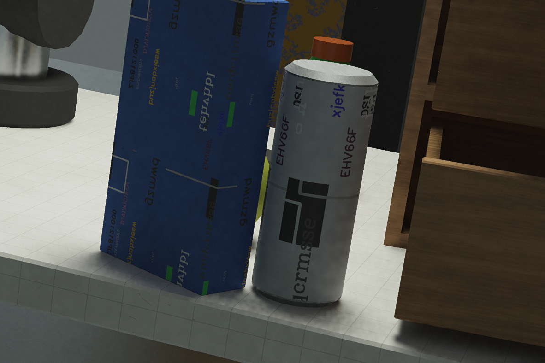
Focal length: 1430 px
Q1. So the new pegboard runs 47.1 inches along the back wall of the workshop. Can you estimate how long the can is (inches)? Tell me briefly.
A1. Approximately 5.4 inches.

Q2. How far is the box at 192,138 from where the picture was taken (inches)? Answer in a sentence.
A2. It's about 31.3 inches away.

